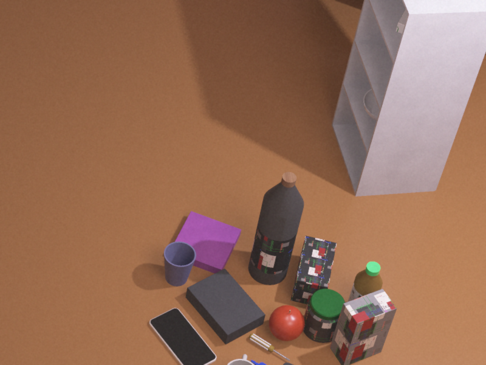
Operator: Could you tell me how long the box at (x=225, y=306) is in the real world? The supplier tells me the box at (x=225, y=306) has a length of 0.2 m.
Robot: 0.2 m
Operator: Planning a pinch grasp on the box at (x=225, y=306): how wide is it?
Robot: about 0.14 m
